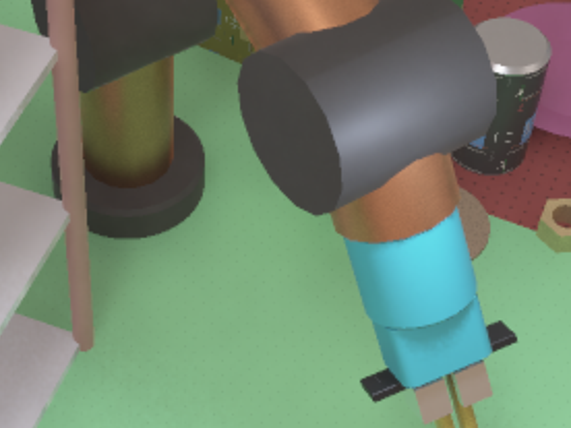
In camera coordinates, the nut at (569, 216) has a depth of 120.2 centimetres.
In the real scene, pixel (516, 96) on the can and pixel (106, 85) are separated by 32.2 centimetres, point to point.
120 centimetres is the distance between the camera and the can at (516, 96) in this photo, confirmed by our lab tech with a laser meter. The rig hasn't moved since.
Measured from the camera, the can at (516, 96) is 120 centimetres away.
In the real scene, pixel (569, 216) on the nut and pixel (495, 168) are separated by 7.4 centimetres, point to point.
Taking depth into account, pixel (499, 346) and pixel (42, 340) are 38 centimetres apart.
